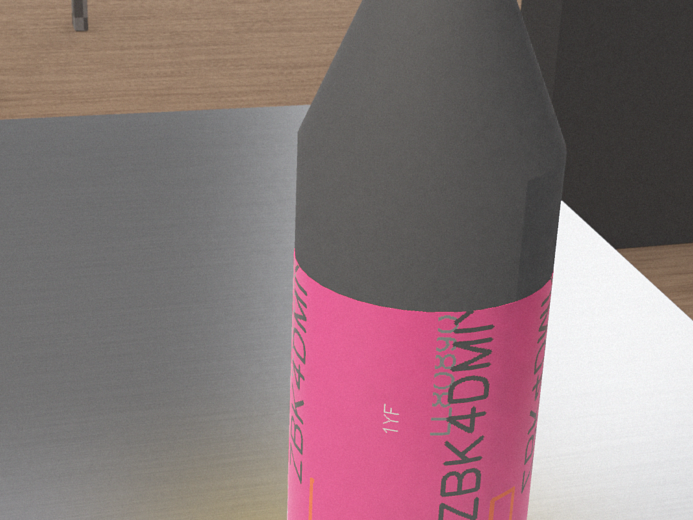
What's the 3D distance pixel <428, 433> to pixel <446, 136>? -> 8.6 centimetres
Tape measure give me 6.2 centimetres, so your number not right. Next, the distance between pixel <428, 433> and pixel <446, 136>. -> 6.2 centimetres
